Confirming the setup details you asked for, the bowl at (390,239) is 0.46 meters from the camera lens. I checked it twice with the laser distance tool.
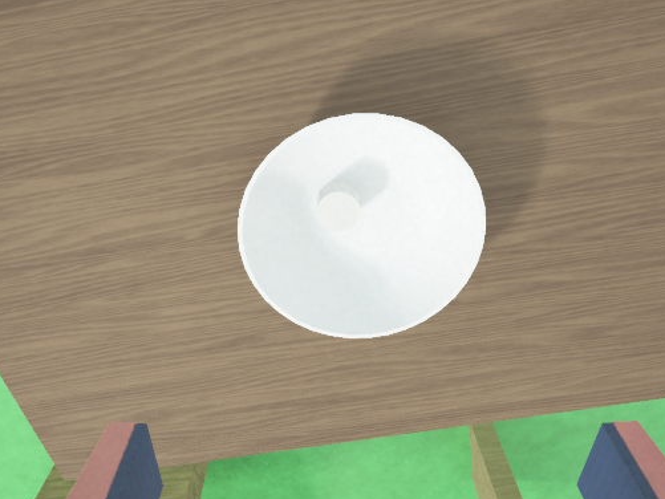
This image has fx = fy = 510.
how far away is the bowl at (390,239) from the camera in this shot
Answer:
0.46 meters
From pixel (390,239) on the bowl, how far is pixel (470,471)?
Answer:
around 2 meters
